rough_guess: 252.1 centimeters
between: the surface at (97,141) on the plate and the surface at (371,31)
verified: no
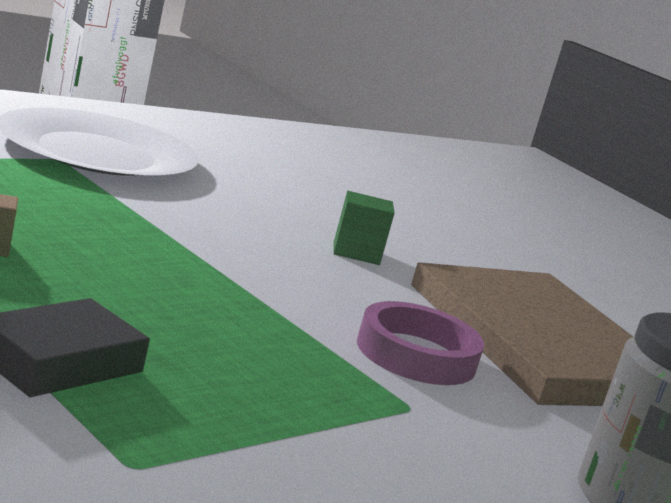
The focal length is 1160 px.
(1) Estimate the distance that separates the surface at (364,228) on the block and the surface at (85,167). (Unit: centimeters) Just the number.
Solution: 28.2
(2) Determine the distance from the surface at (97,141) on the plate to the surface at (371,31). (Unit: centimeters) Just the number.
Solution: 346.7
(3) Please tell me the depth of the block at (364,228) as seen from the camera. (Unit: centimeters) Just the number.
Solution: 108.1
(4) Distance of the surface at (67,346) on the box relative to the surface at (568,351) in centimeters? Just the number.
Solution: 41.7
